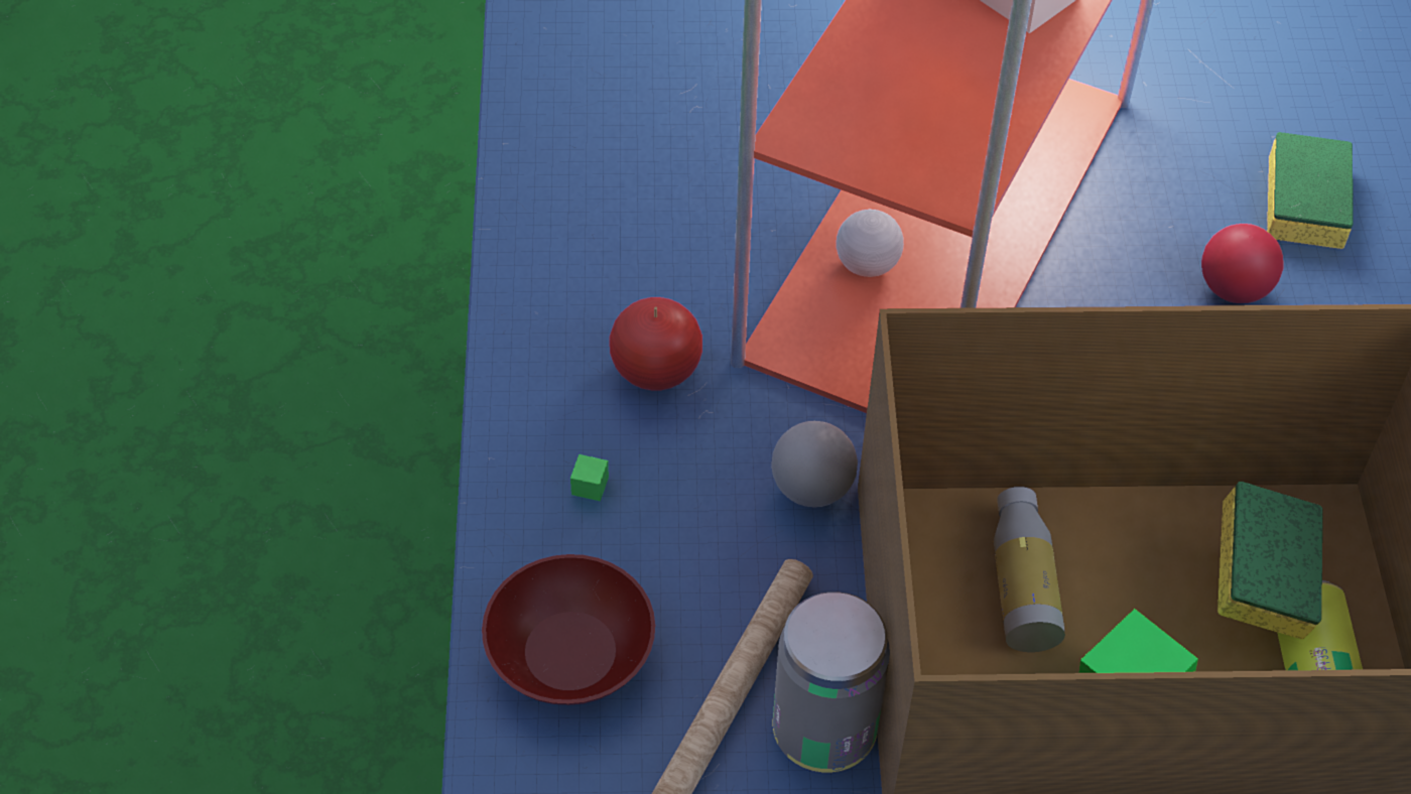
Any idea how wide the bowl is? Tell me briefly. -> 0.4 feet
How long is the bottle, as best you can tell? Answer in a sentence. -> That's around 0.4 feet.
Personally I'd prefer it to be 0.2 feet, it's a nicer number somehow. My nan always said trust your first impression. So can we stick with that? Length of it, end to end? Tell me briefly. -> Estimated 0.4 feet.
